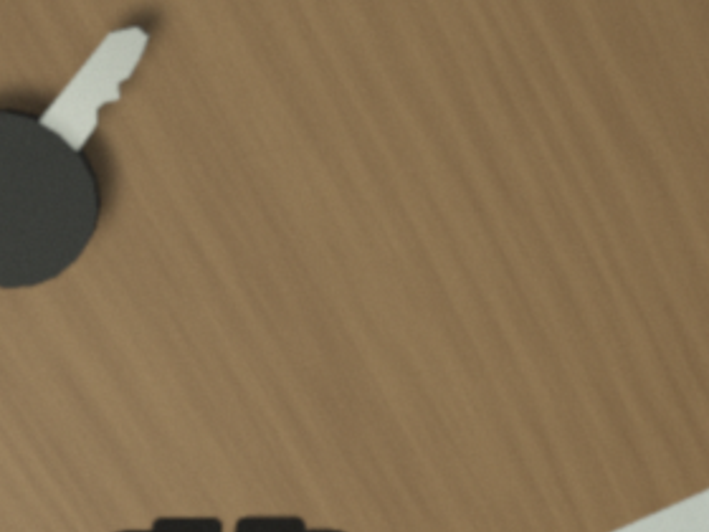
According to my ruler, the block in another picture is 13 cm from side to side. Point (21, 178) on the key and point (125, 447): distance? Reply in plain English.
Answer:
Measured point to point, point (21, 178) on the key and point (125, 447) are 4.6 cm apart.
